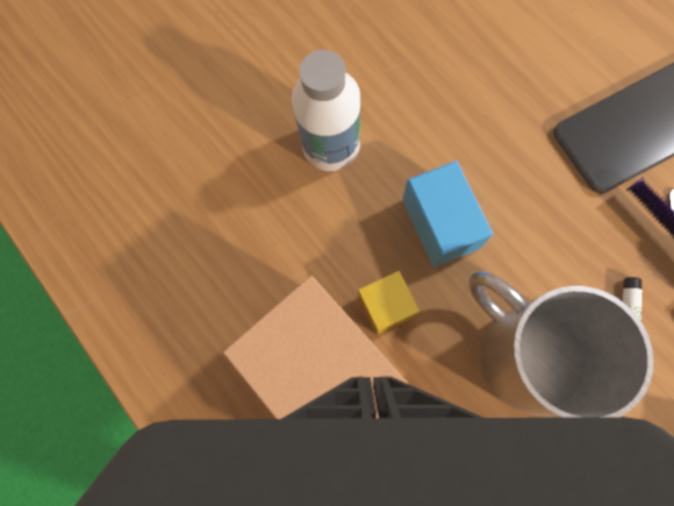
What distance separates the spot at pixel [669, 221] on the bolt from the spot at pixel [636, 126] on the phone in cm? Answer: 8.8
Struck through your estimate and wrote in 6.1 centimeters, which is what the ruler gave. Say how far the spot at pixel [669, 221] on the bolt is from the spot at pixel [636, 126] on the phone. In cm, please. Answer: 6.1
